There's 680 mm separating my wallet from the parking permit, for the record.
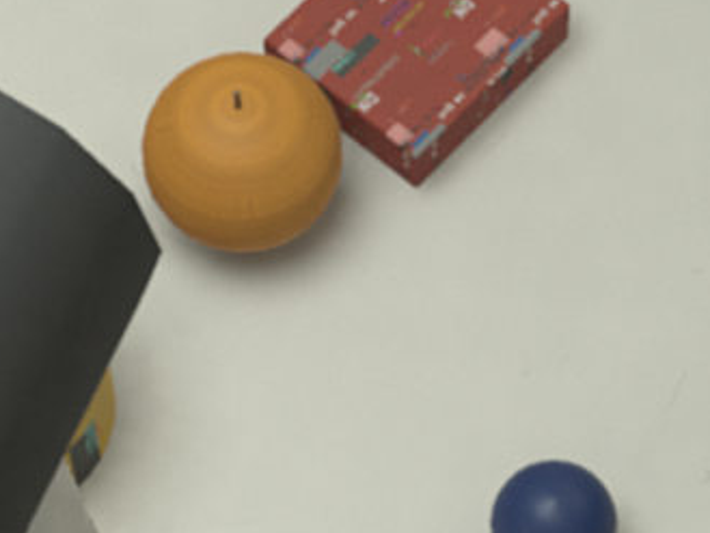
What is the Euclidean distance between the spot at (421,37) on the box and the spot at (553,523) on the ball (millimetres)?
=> 200 mm
